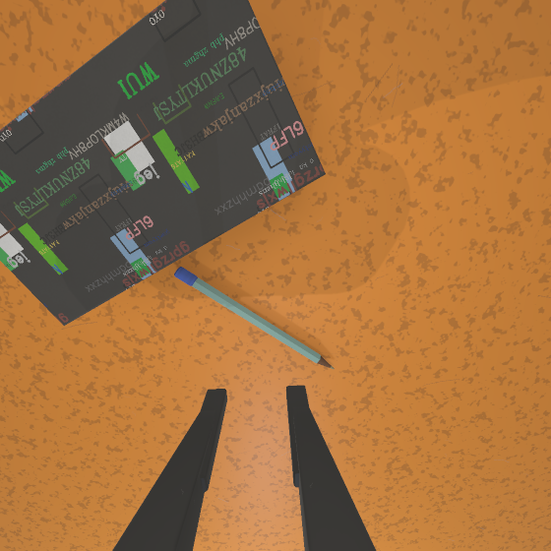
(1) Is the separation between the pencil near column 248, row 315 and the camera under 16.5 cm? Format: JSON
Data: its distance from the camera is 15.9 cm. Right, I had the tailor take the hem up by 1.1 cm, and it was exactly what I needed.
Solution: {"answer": true}
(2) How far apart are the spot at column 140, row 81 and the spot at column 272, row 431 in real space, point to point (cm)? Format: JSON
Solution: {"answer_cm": 24.1}
